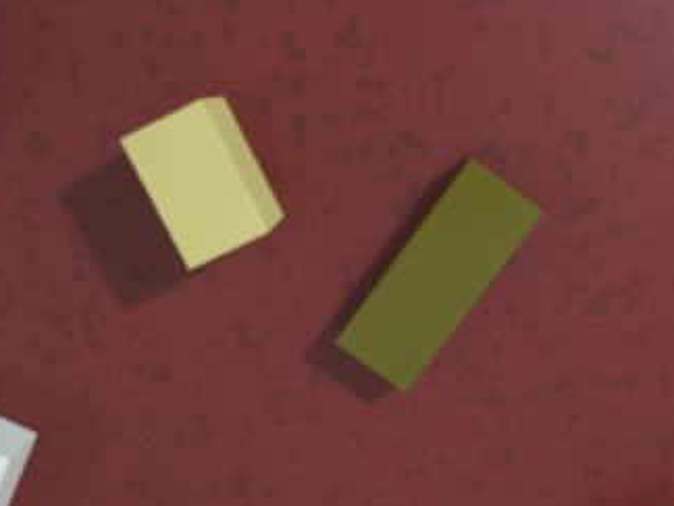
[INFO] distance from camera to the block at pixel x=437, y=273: 29.9 cm
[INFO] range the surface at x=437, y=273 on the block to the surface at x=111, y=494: 13.3 cm
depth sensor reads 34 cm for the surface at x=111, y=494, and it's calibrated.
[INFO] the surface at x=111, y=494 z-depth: 34 cm
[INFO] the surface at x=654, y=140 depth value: 30.7 cm
